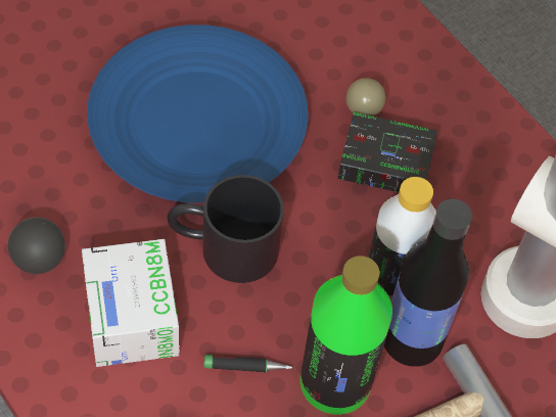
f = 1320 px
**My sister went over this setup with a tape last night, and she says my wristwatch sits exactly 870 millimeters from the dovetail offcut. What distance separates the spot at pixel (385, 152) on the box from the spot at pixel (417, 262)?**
248 millimeters

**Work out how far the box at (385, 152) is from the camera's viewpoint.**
1382 millimeters

